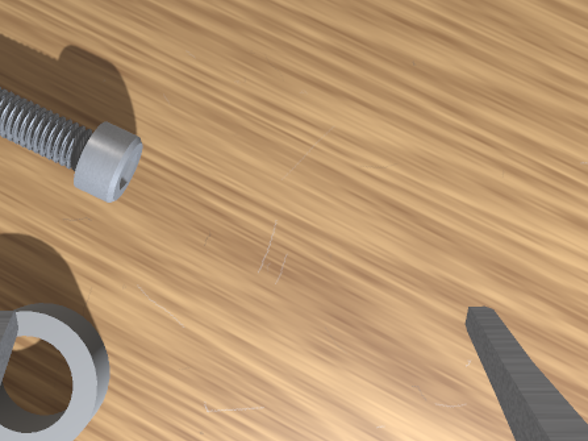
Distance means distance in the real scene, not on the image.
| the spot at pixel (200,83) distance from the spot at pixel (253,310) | 0.082 m |
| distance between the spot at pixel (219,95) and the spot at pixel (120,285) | 0.076 m |
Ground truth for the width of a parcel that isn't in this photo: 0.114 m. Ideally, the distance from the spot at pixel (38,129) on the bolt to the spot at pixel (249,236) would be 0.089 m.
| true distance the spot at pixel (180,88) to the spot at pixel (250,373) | 0.103 m |
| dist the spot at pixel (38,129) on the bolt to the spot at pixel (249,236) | 0.081 m |
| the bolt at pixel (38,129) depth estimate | 0.217 m |
